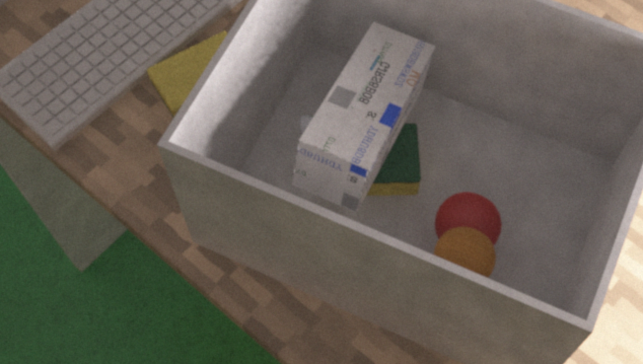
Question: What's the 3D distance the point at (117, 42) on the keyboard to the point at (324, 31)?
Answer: 253 mm

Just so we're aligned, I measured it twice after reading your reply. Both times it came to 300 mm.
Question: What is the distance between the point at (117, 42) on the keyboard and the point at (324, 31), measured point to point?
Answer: 300 mm

